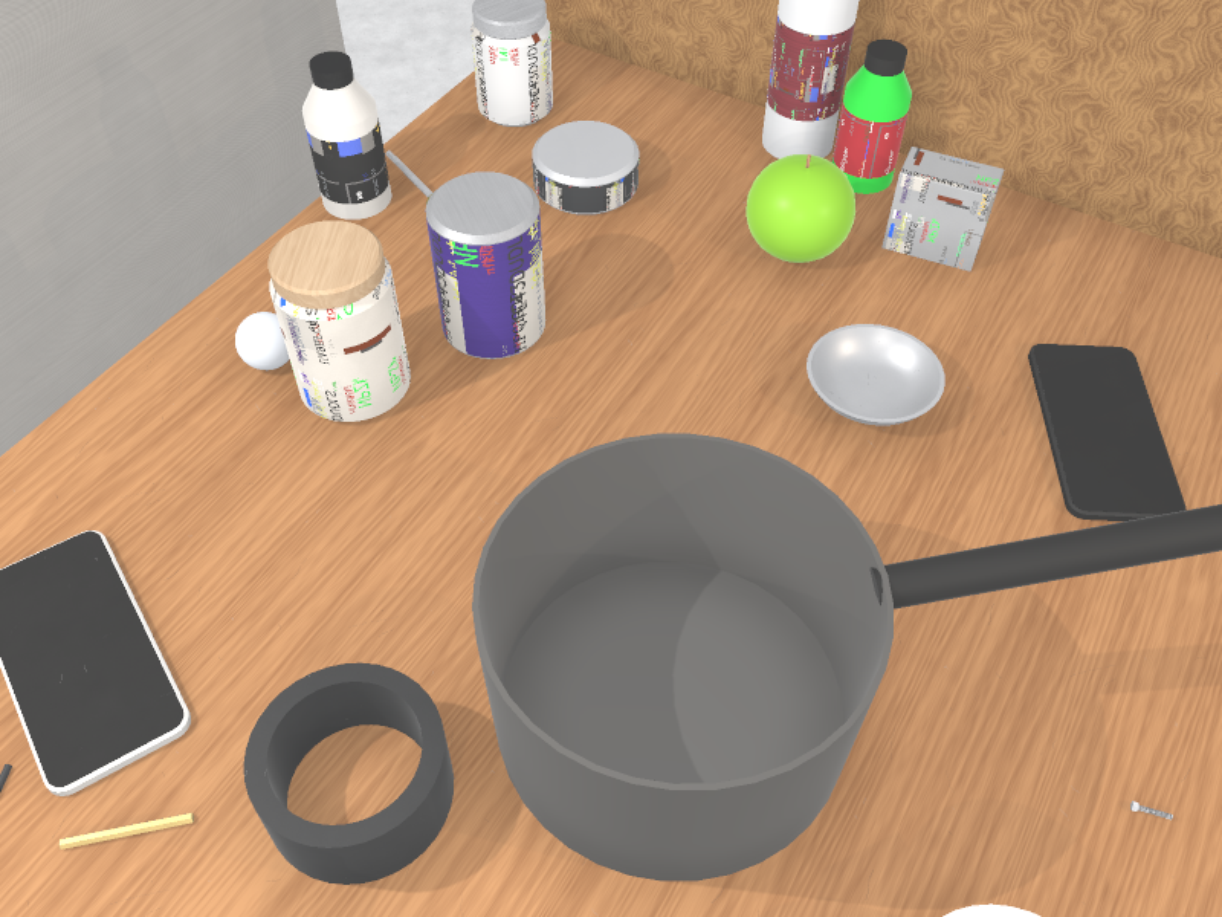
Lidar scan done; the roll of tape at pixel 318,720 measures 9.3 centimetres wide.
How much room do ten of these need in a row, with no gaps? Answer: 93 centimetres
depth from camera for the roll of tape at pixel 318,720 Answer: ~60.4 centimetres
